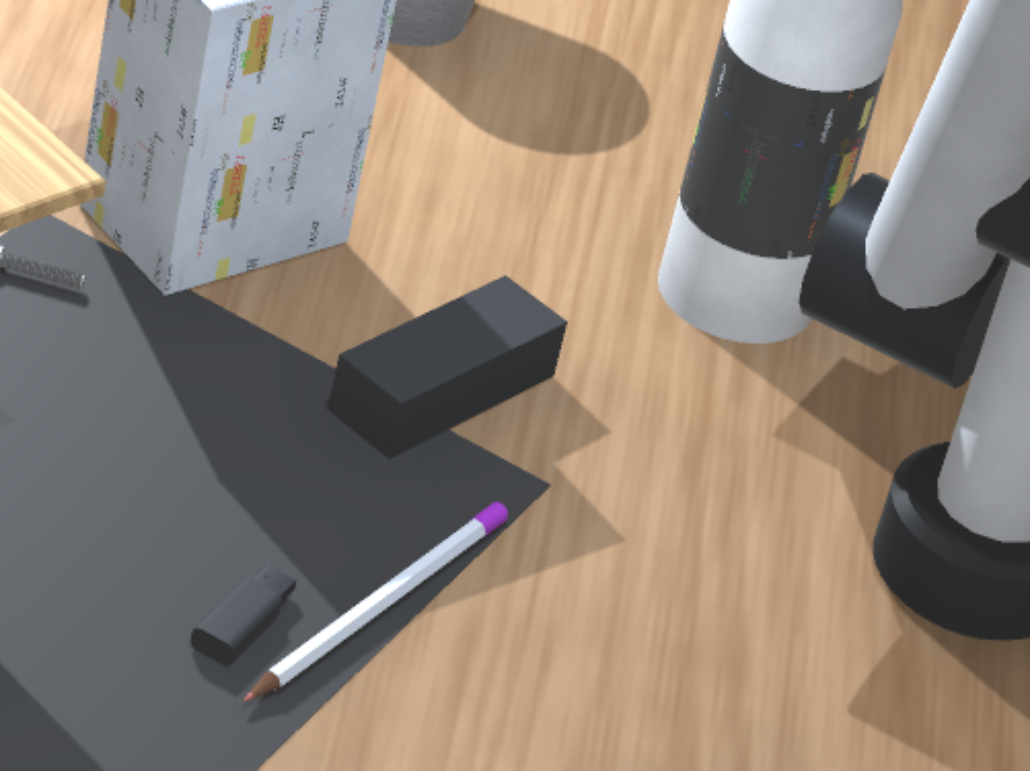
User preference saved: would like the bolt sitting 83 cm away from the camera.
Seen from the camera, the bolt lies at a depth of 136 cm.
